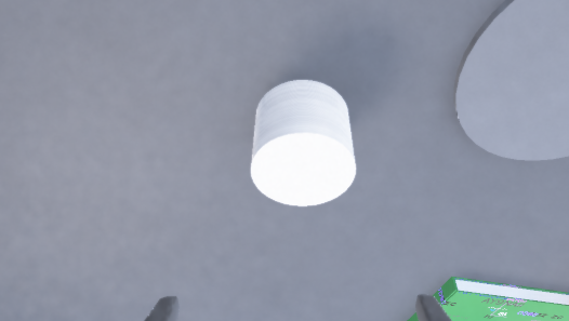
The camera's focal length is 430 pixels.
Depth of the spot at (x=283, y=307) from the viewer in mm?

334 mm

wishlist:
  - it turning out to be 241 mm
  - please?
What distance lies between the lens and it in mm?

334 mm

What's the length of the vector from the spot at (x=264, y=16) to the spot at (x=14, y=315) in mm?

325 mm

